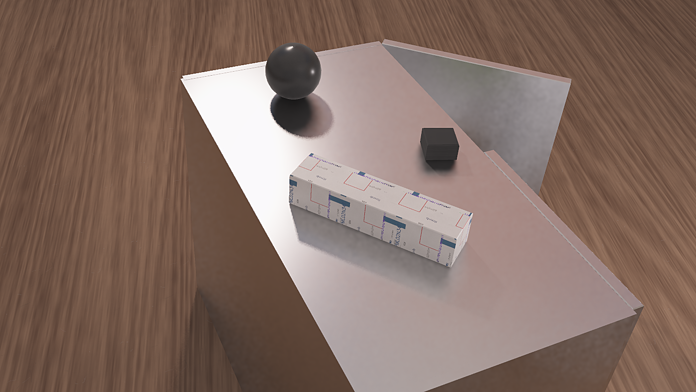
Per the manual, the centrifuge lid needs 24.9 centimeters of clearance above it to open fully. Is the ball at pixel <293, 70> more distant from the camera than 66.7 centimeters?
Yes
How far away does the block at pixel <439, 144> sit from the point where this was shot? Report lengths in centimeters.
Around 87.2 centimeters
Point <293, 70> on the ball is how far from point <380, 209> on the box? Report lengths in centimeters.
Around 23.8 centimeters
